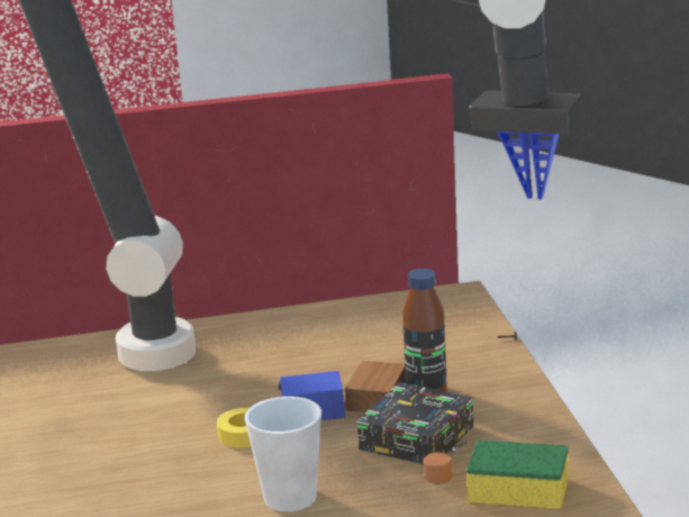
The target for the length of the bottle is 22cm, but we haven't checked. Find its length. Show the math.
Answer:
Depth ≈ 182.7 cm
Edges: (421, 268), (426, 386)
Apparent span = √((426 − 421)² + (386 − 268)²) = 118 px
Focal length ≈ 1630 px
Actual span = depth × apparent span / focal length = 182.7 × 118 / 1630 = 13.2 cm
